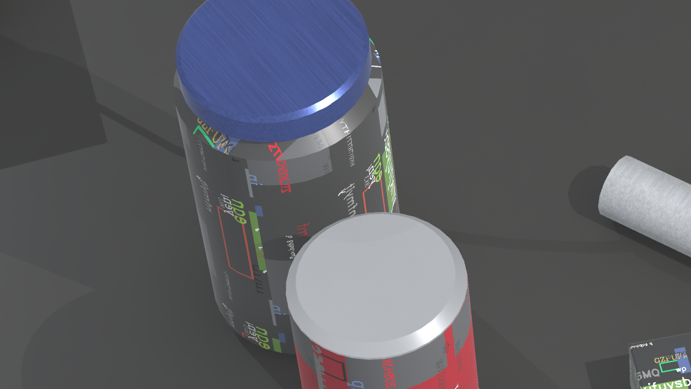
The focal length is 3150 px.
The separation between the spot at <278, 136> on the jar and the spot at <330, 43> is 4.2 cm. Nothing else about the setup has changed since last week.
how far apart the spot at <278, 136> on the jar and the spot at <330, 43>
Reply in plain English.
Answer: I get 4.2 cm.
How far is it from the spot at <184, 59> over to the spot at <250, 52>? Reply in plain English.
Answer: Straight line: 2.5 cm.
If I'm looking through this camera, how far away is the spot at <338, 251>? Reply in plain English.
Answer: The depth is 114.8 cm.
